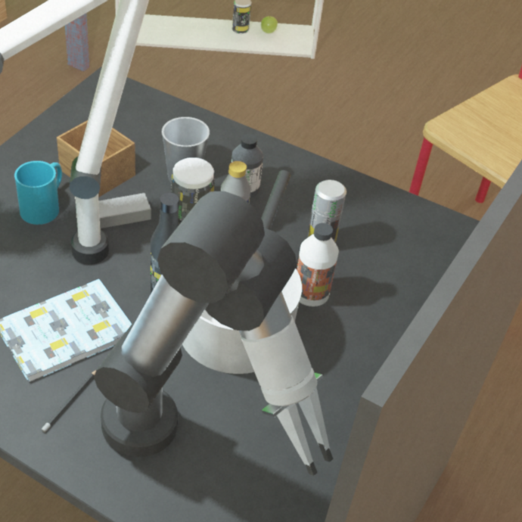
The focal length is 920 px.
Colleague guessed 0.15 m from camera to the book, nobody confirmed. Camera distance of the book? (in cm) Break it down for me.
Physical size ≈ 20.0 cm
Opposite edges: (11, 352), (117, 306)
Apparent size = sqrt((117 - 11)^2 + (352 - 306)^2) = 116 px
Distance = focal length * physical size / apparent size = 920 * 20.0 / 116 = 158.6 cm
